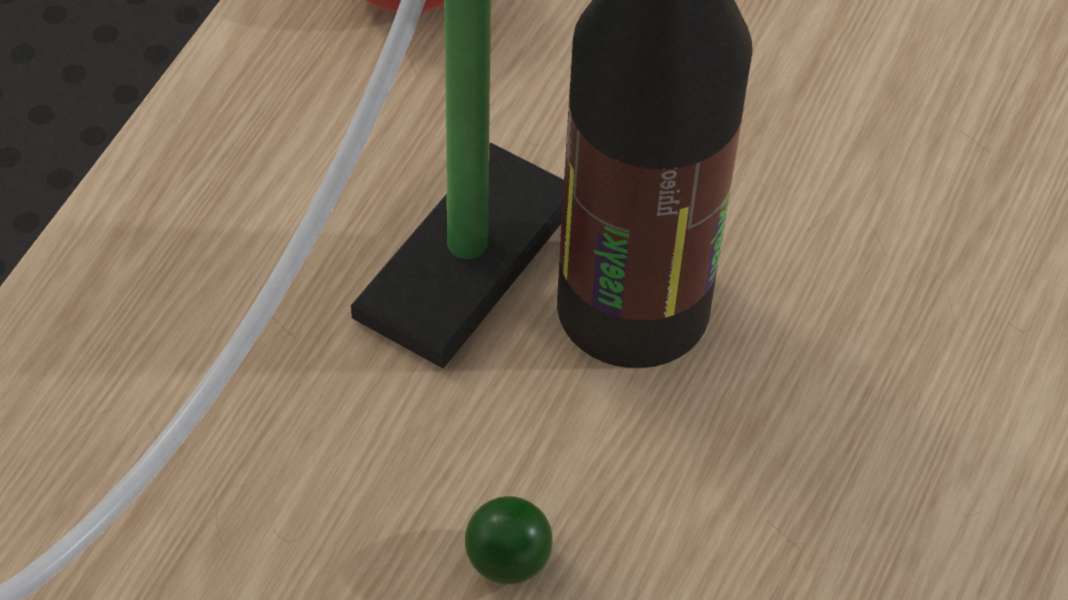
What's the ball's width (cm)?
Approx. 3.9 centimeters.
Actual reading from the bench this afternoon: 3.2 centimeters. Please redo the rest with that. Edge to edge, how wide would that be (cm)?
3.2 centimeters.
